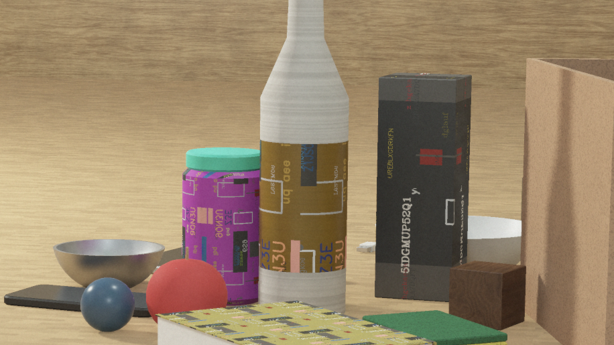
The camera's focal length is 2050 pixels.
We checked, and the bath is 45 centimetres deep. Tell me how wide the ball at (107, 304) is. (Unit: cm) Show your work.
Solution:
Depth ≈ 166.8 cm
Opposite edges: (80, 304), (134, 304)
Size in pixels = 134 − 80 = 54 px
Physical size = depth × size in pixels ÷ focal length = 166.8 × 54 ÷ 2050 = 4.4 cm
